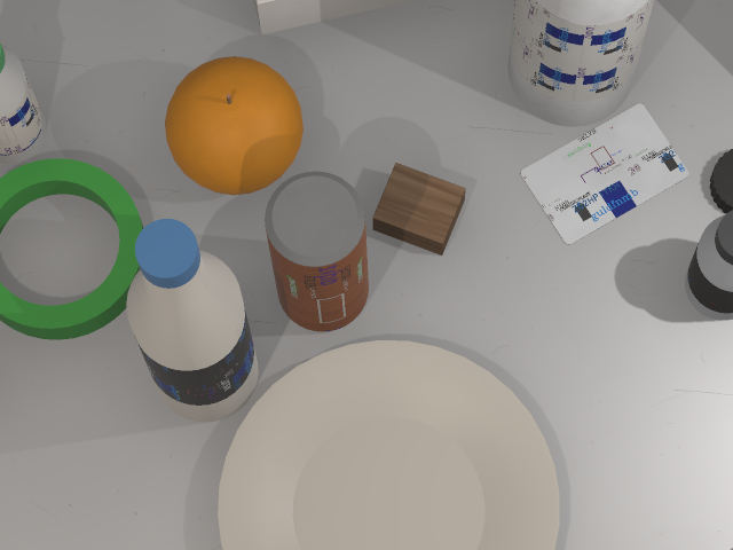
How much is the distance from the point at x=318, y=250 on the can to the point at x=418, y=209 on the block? ~13.7 centimetres
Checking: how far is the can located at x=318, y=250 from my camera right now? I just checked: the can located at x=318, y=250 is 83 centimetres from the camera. 83 centimetres
